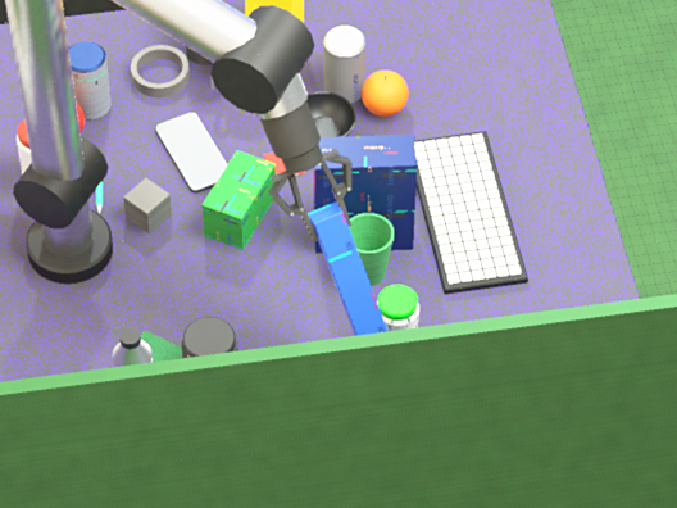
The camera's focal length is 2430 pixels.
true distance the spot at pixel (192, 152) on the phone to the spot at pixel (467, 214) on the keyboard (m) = 0.5
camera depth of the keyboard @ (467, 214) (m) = 3.8
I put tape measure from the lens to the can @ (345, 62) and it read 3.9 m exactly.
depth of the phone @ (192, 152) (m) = 3.9
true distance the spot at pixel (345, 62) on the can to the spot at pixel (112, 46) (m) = 0.4
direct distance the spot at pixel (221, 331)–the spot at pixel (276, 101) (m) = 0.4
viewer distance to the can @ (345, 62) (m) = 3.9
